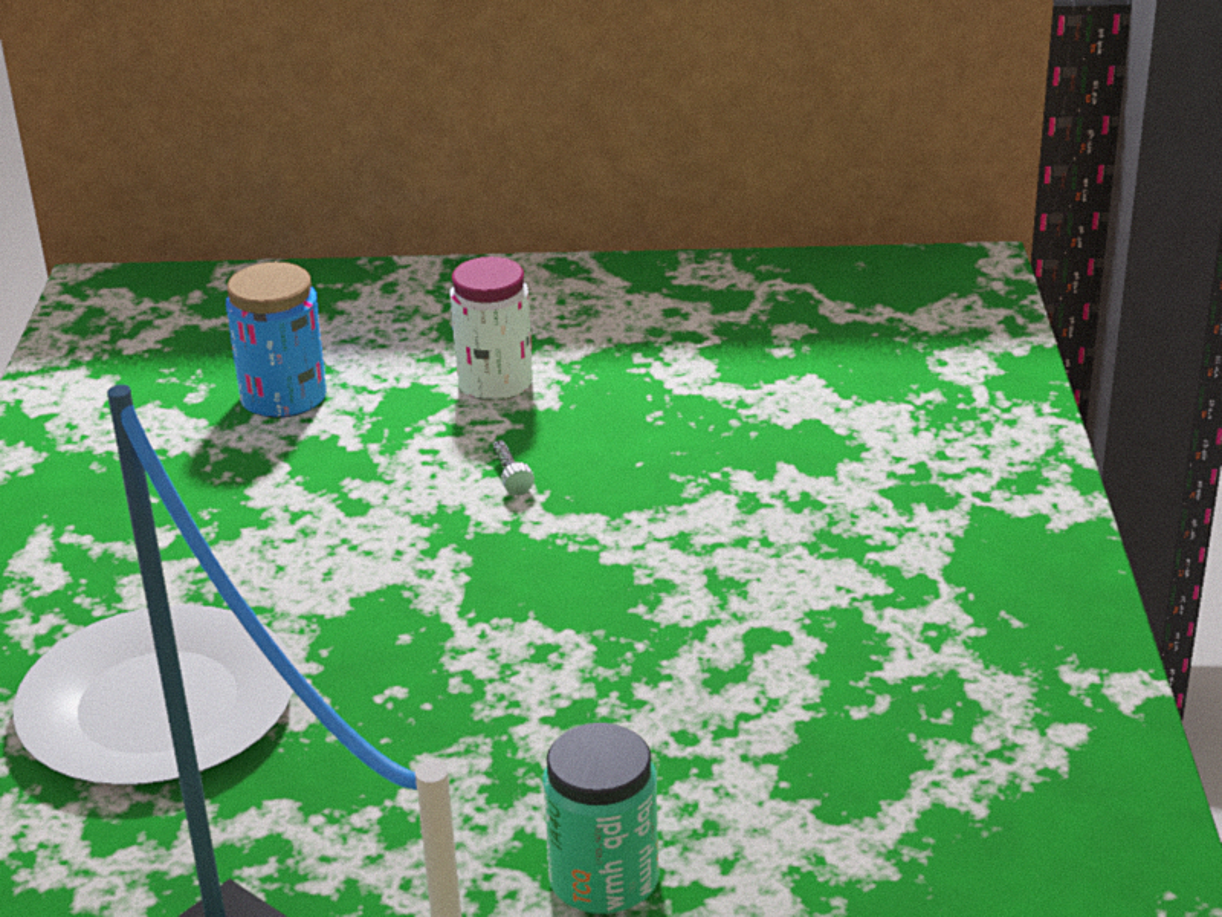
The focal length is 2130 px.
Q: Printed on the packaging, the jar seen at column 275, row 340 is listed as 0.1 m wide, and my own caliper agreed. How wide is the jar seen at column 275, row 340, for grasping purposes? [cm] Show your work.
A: Real size = 10.0 cm (as stated)
No estimate is needed, so the answer is 10.0 cm.
